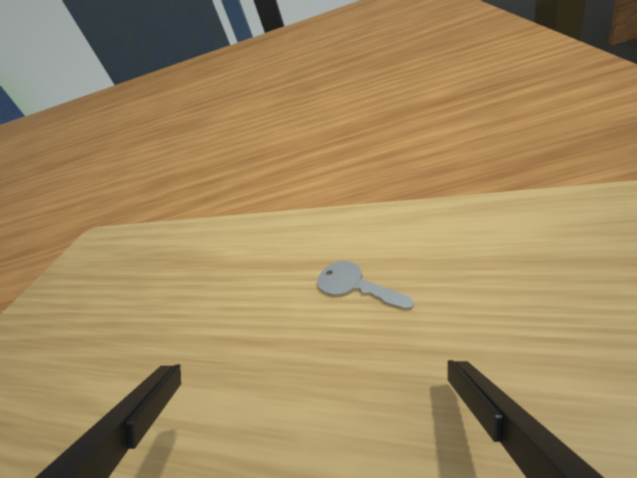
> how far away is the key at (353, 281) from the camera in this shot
I'd say 20.5cm.
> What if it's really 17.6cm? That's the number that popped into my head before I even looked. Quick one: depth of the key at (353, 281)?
20.5cm, roughly.
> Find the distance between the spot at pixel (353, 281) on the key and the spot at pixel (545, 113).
Roughly 20.5cm.
